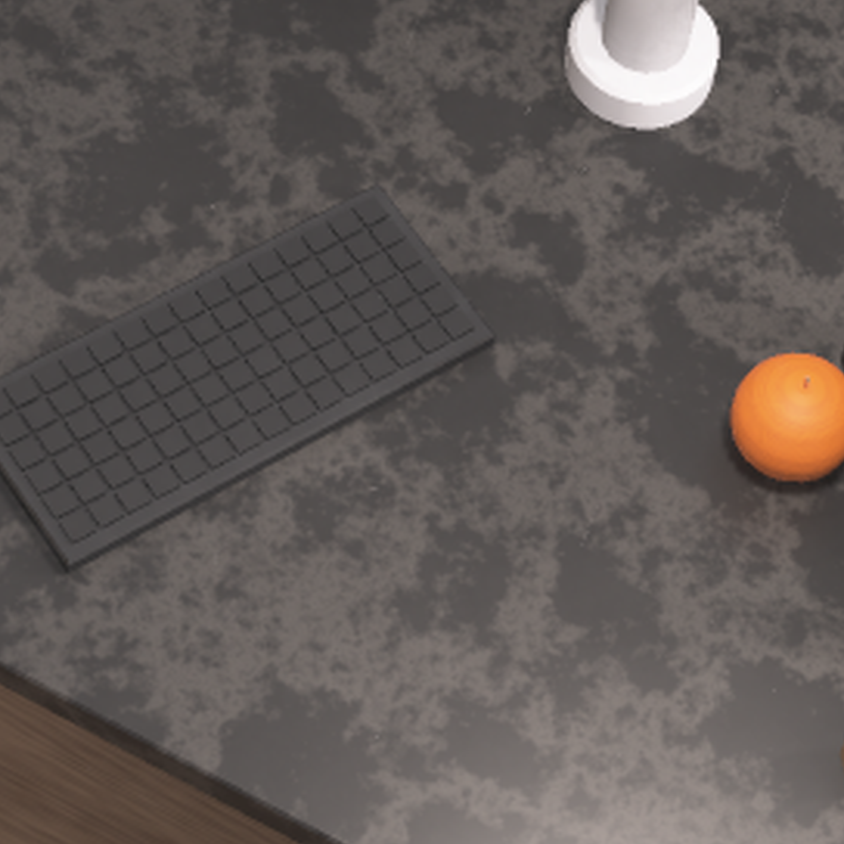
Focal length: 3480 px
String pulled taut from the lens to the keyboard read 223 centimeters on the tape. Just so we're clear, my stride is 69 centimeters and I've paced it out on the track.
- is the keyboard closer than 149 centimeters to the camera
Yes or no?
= no
